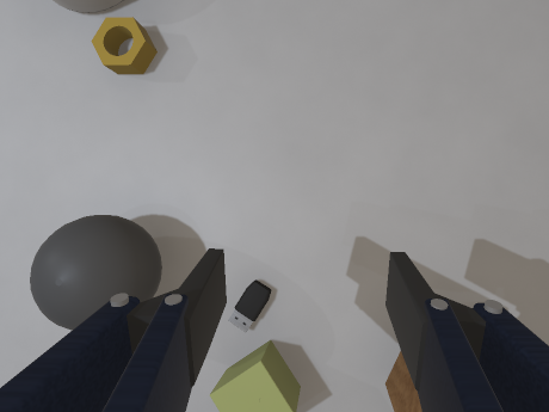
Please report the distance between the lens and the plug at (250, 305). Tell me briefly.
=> About 23.6 centimeters.
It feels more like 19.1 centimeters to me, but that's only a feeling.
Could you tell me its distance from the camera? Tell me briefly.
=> 23.6 centimeters or so.
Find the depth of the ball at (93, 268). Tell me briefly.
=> Its depth is about 19.4 centimeters.
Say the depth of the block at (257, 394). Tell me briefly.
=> The camera is 20.8 centimeters from the block at (257, 394).
